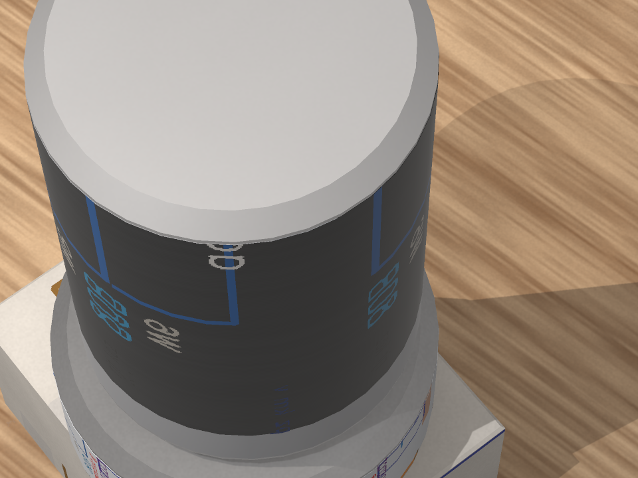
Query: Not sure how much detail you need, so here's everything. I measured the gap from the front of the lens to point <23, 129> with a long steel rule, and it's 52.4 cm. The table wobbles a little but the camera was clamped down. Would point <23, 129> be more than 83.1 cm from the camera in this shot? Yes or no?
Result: No
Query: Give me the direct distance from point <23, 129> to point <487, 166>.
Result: 10.2 cm
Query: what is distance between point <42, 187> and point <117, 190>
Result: 18.6 cm
